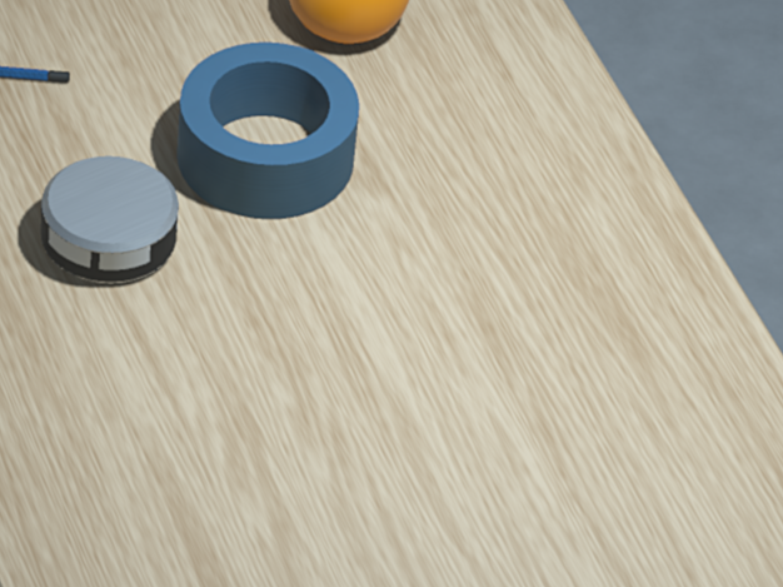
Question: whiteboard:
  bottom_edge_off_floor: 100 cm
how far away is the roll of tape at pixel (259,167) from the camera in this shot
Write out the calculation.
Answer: Physical span ~ 11.0 cm
Edge pixels: (179, 123), (355, 138)
Span in the image = sqrt((355 - 179)**2 + (138 - 123)**2) = 177 px
Focal length ~ 4060 px
Depth = focal length * physical span / span in the image = 4060 * 11.0 / 177 = 252.3 cm
